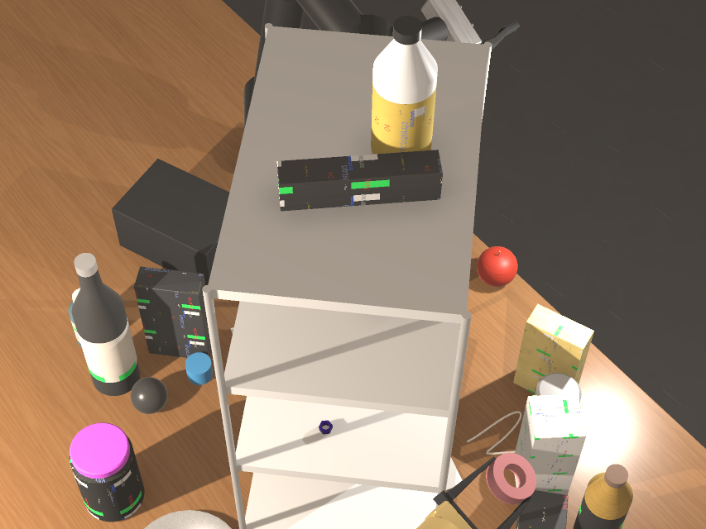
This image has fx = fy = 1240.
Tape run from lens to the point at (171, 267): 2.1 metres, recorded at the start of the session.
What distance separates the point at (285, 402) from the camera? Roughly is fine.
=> Around 1.7 metres
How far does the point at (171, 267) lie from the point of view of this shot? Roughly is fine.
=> 2.1 metres
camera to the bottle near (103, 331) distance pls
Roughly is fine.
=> Around 1.8 metres
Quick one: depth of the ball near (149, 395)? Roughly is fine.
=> Around 1.9 metres
